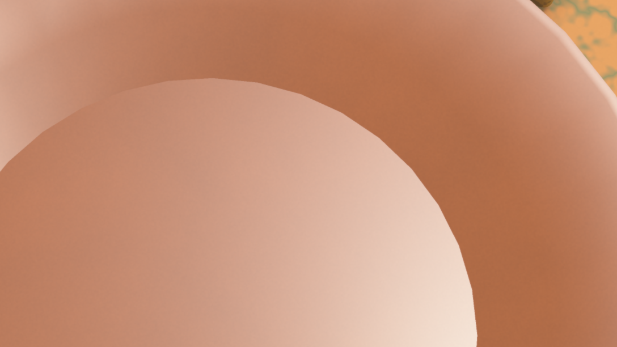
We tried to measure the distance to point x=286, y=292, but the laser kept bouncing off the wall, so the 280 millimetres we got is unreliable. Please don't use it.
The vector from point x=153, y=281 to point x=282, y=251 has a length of 36 millimetres.
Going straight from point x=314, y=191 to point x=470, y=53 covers 57 millimetres.
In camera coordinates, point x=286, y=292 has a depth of 426 millimetres.
